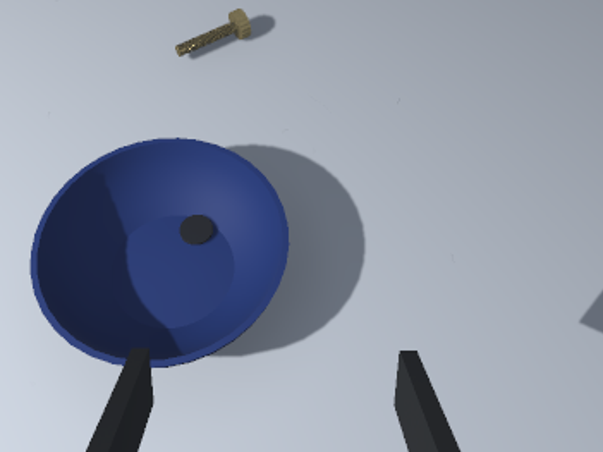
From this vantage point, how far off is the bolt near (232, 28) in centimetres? 36
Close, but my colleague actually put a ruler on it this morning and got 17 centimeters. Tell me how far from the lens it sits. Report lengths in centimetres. 17
